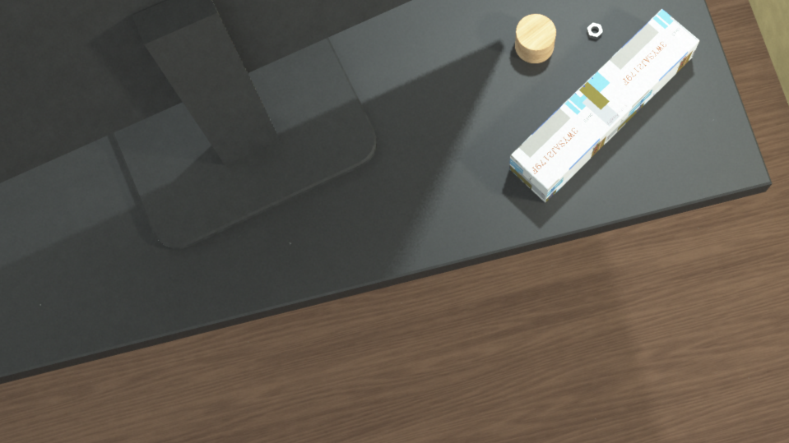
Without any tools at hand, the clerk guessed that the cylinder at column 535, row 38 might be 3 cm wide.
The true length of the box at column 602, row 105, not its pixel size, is 20.9 cm.
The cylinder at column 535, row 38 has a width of 3.6 cm.
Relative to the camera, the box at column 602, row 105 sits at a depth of 103 cm.
